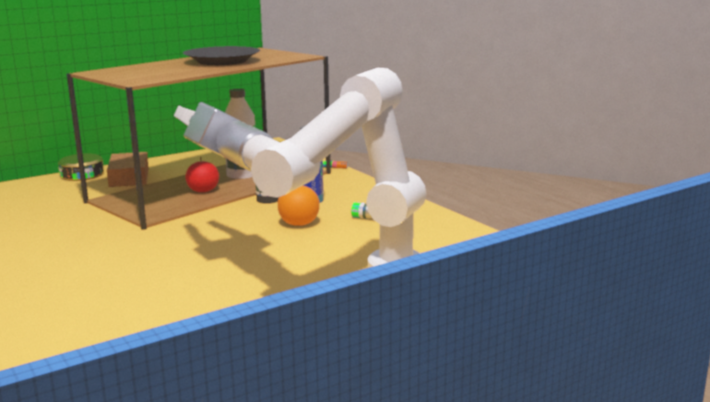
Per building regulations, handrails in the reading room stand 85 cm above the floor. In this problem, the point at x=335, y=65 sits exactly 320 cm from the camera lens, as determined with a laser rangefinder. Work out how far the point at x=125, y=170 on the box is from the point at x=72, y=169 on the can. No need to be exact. Approximately 9 cm
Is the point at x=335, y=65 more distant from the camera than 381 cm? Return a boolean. False
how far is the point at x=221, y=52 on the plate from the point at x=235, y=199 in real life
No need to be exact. Approximately 21 cm
